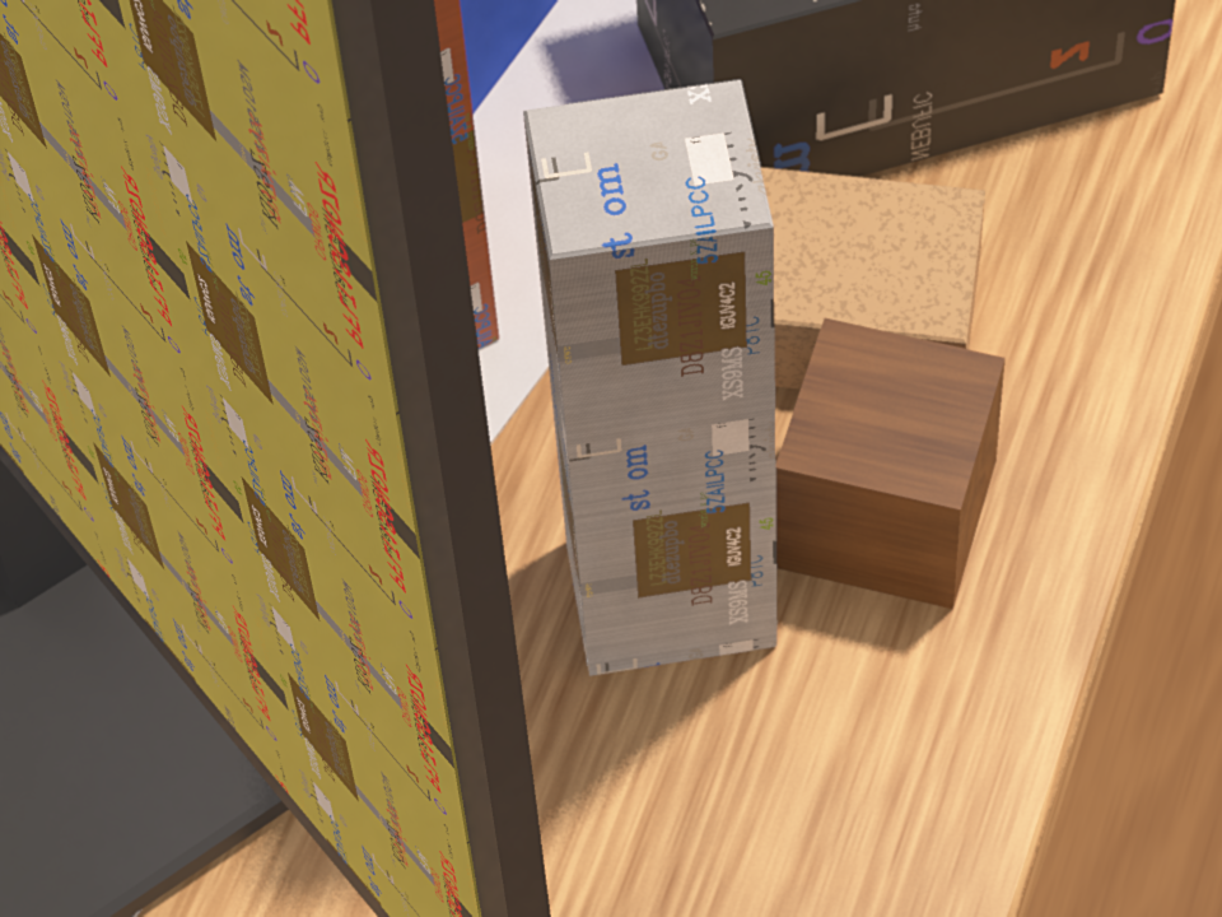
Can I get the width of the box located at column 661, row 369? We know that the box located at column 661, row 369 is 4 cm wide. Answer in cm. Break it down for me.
True size = 4.0 cm (from the question)
So the width is 4.0 cm.
